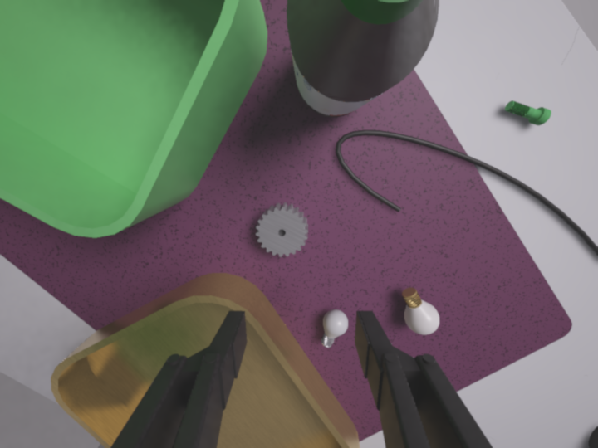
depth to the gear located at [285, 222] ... 8.7 in
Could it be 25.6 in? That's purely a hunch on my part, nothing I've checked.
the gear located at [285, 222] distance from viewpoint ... 8.7 in
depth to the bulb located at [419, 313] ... 9.4 in
